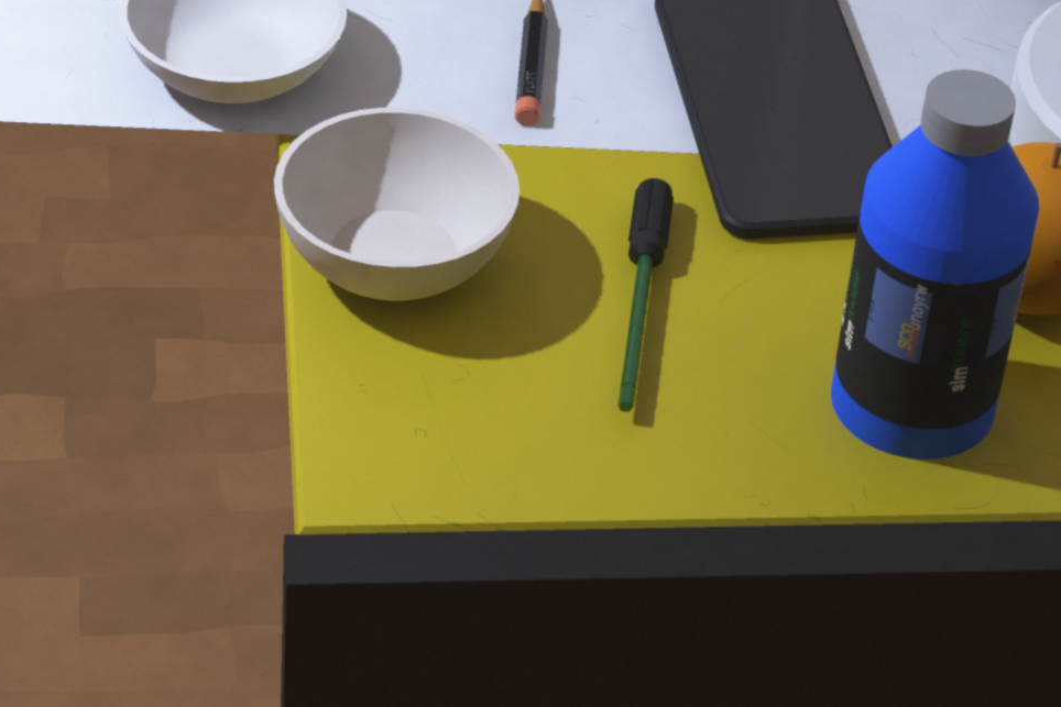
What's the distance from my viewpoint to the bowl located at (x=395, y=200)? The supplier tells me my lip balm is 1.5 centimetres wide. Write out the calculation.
Real size: about 8.8 cm
Endpoints: (276, 203), (516, 203)
Size in the image = 516 - 276 = 240 px
Focal length: about 3320 px
Depth = focal length * real size / size in the image = 3320 * 8.8 / 240 = 121.7 cm
